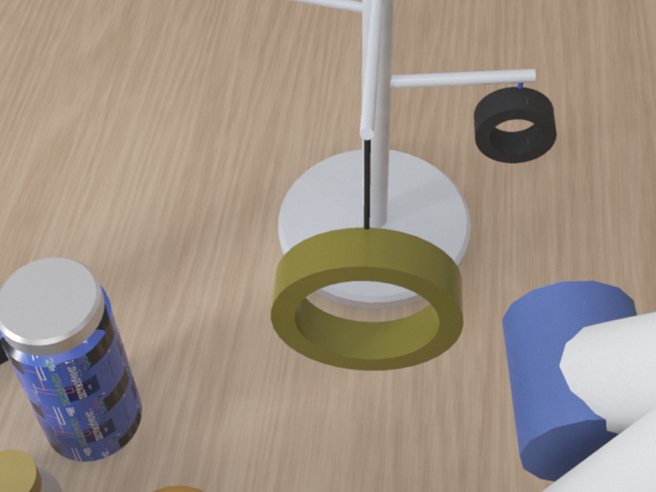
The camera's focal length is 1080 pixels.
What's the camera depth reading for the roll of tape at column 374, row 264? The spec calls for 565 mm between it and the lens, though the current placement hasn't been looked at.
531 mm
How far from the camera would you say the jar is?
571 mm
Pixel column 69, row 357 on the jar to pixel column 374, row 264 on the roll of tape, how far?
174 mm
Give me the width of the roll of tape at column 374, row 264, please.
97 mm
